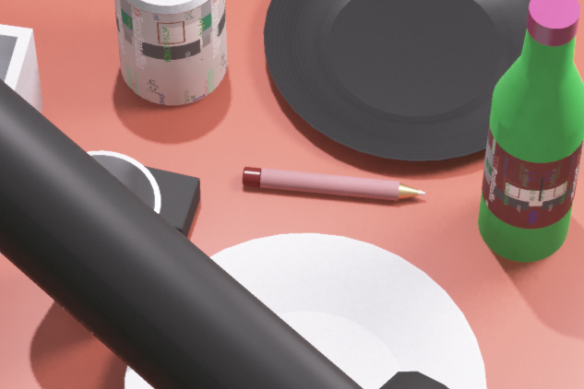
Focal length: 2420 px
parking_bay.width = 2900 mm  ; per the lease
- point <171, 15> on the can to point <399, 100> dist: 183 mm
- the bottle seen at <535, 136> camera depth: 1476 mm
